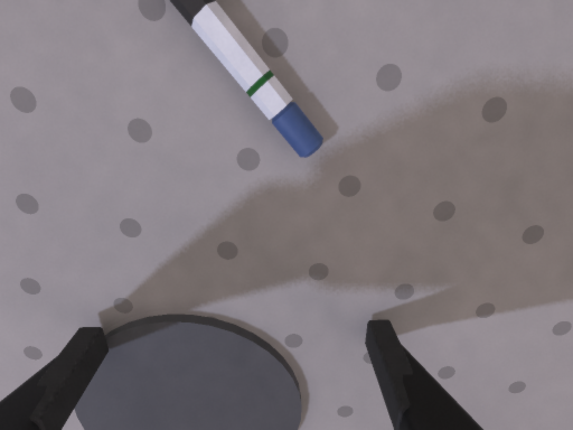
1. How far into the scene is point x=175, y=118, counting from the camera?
About 0.089 m
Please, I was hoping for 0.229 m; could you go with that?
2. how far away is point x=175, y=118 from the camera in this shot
About 0.089 m
